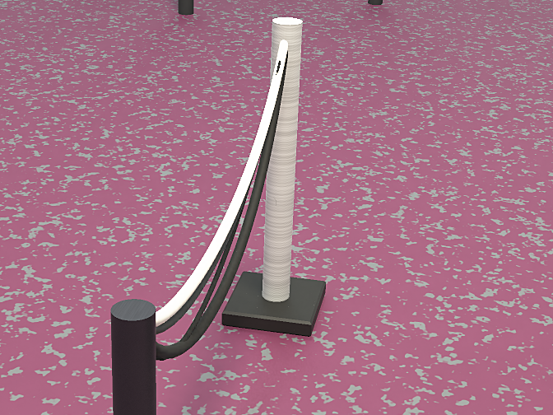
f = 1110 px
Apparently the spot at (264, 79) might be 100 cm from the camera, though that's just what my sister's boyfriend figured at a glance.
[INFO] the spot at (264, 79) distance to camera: 166 cm.
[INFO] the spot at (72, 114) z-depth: 148 cm.
